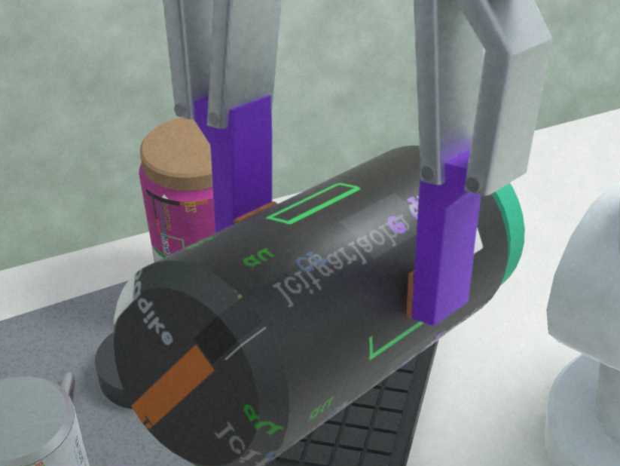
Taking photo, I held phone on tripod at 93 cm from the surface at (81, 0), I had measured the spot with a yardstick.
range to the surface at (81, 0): 93 cm
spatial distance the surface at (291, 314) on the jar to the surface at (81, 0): 70.7 cm
